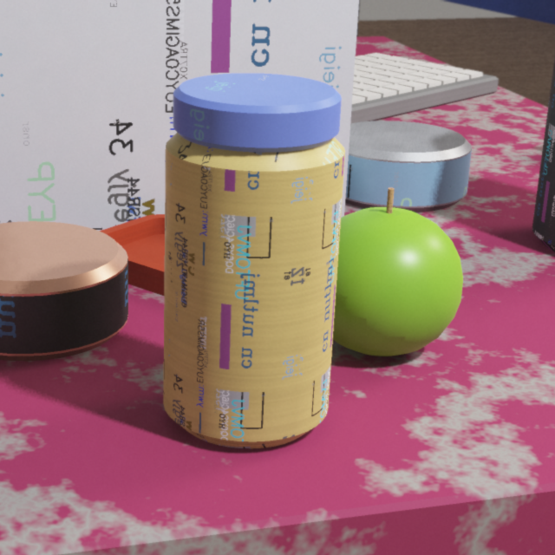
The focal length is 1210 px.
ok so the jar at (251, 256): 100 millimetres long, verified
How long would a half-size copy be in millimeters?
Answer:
50
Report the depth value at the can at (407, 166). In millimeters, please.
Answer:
520
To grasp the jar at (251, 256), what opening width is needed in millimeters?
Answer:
45
